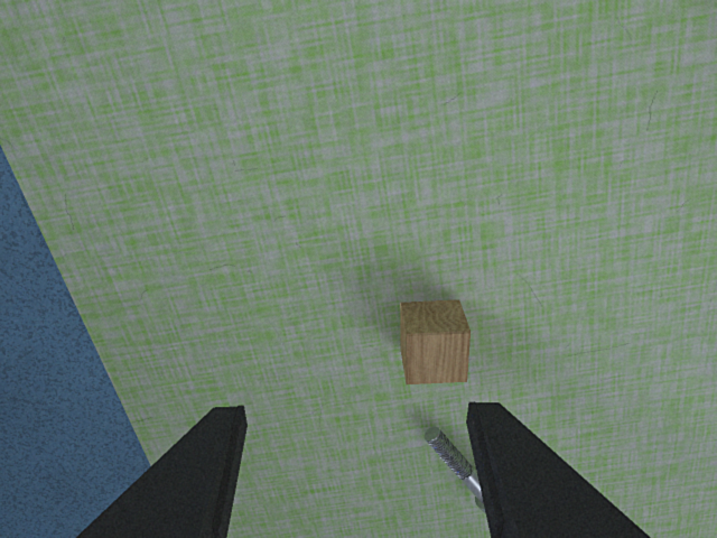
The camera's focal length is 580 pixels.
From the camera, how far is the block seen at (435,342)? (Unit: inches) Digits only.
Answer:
8
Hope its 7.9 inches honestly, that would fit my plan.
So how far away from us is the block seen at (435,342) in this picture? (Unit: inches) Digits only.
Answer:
8
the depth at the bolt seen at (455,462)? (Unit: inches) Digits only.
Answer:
9.8
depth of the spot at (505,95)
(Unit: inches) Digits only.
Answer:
7.4
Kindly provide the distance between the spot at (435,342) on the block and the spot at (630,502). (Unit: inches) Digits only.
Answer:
6.1
